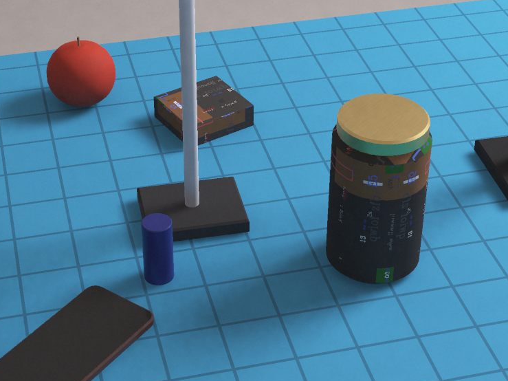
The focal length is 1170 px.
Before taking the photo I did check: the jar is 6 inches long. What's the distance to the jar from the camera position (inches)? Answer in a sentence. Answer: The camera is 35 inches from the jar.
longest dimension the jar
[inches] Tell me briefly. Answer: Using the given value, 6 inches.
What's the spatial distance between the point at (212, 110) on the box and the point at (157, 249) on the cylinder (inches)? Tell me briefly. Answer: Straight line: 9 inches.
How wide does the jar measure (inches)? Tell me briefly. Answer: 3 inches
